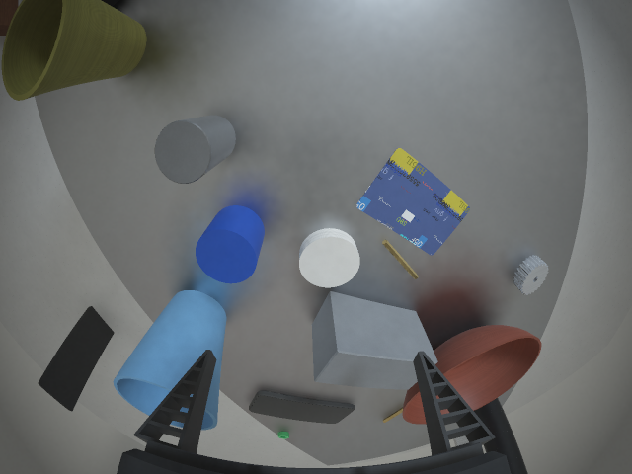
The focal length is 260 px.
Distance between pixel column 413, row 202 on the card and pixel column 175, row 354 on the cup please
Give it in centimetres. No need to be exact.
21
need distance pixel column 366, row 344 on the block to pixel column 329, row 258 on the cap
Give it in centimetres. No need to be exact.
7
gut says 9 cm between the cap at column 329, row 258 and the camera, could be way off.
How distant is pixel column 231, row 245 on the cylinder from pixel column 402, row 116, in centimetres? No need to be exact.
14
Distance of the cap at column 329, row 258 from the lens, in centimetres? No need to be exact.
19
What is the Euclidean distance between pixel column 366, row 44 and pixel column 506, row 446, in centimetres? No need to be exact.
50
